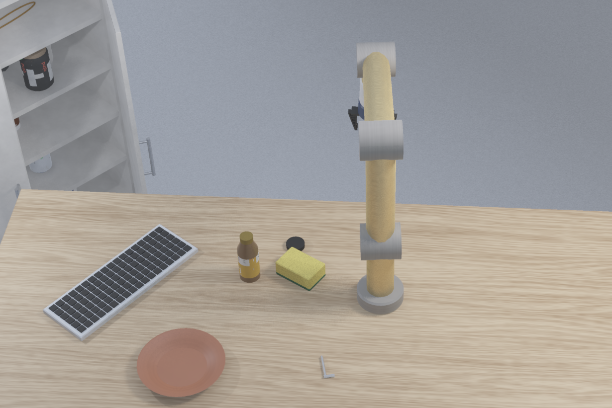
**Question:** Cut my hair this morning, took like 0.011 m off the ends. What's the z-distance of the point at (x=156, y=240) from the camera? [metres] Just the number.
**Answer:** 3

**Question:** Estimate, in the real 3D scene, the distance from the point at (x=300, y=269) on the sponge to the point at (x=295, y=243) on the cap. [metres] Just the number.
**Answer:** 0.11

